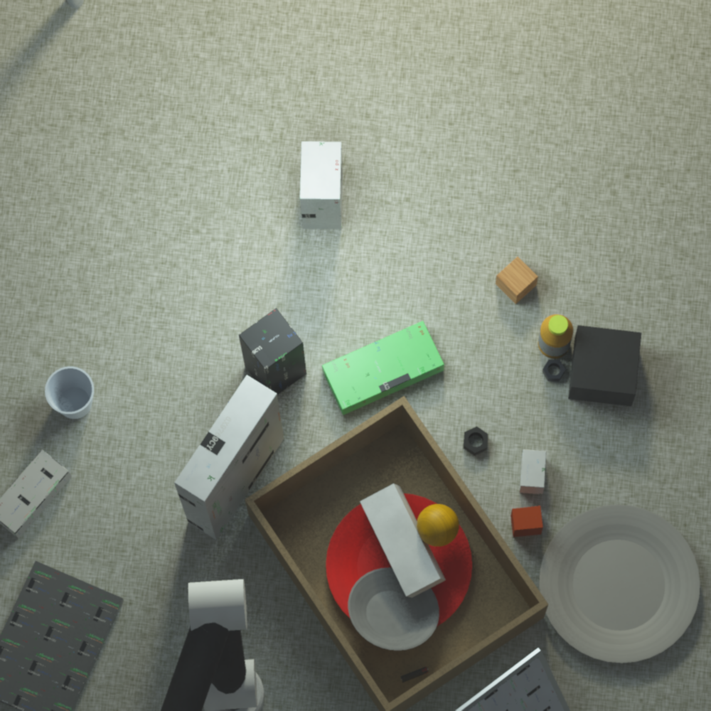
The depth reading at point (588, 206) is 4.38 m.
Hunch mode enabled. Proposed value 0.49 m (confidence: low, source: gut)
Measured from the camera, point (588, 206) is 4.38 m away.
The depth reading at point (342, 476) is 4.26 m.
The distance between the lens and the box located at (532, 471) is 4.21 m.
